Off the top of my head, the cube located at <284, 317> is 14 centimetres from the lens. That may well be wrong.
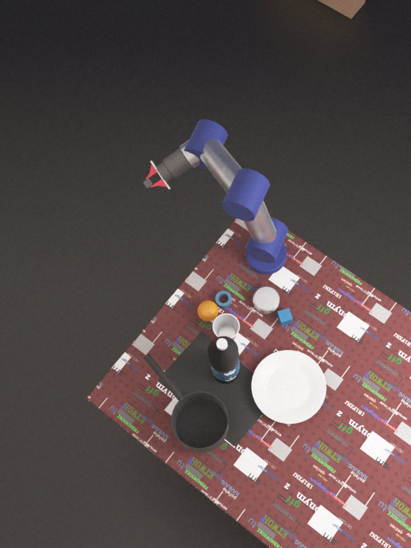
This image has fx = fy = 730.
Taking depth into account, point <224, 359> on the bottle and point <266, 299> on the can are 36 centimetres apart.
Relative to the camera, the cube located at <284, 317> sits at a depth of 232 centimetres.
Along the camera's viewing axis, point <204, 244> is 332 centimetres out.
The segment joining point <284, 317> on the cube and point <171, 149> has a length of 145 centimetres.
